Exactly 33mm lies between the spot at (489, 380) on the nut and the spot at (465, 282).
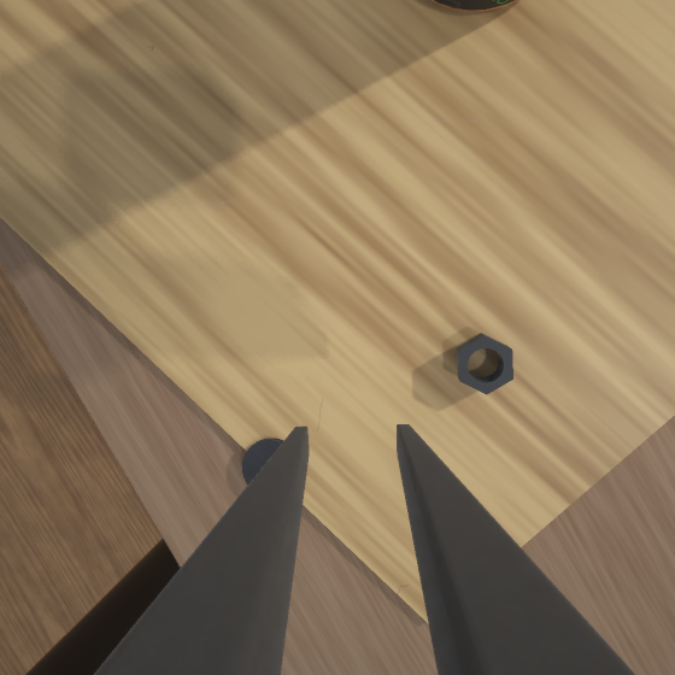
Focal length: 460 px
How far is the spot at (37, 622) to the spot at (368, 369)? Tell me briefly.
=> Straight line: 1356mm.
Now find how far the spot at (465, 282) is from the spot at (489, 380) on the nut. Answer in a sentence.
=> I get 33mm.
